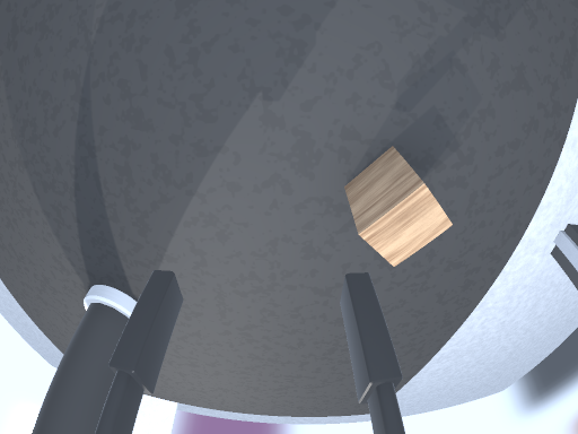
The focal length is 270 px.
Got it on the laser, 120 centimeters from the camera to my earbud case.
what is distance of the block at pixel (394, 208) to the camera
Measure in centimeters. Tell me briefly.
13 centimeters.
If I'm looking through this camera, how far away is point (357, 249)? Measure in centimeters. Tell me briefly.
Maybe 21.5 centimeters.
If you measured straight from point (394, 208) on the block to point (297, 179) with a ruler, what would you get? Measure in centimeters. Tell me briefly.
About 7.2 centimeters, straight-line.
